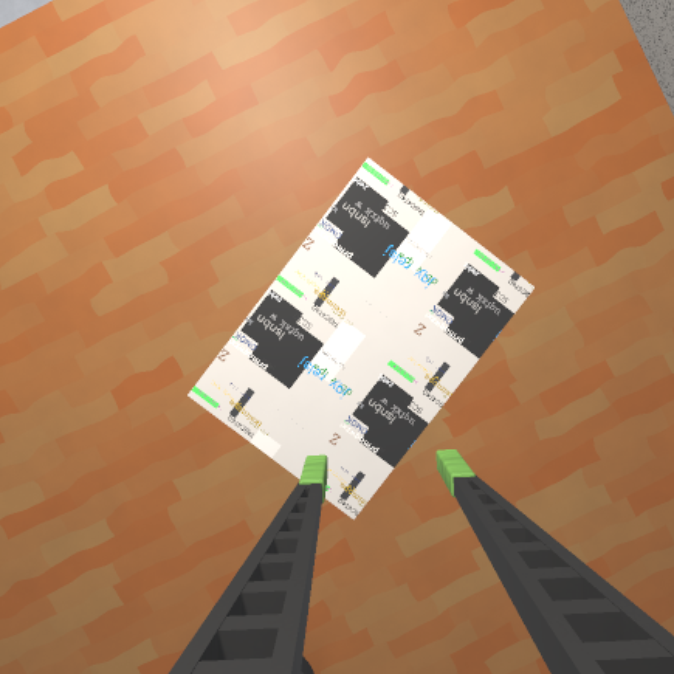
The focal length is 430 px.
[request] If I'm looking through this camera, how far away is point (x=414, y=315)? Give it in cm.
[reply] 42.6 cm
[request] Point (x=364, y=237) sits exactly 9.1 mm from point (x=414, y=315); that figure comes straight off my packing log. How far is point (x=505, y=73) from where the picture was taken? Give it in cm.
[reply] 39.6 cm
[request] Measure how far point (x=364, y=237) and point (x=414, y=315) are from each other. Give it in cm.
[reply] It looks closer to 9.1 cm, so I'd double-check that 9.1 mm.
